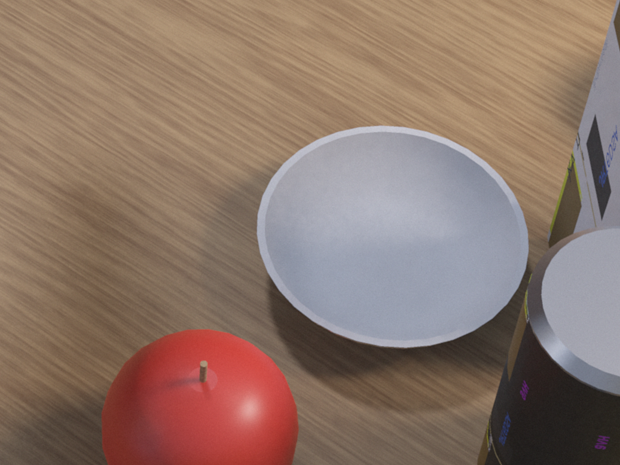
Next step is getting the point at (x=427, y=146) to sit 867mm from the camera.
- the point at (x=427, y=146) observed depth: 801mm
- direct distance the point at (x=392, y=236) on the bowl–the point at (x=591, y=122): 104mm
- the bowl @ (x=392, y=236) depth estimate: 795mm
